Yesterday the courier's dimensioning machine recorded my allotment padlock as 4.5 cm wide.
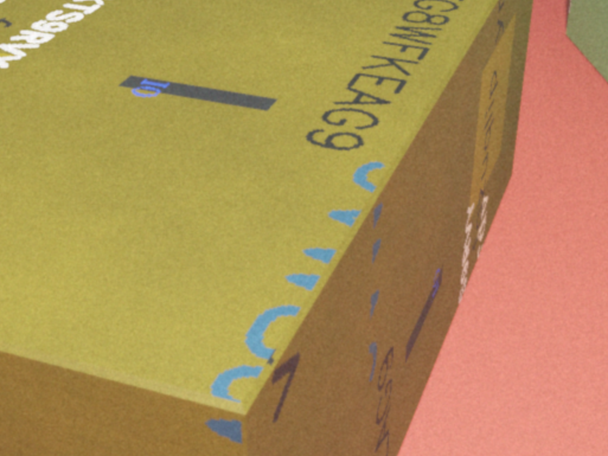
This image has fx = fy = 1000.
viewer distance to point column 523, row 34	26.7 cm
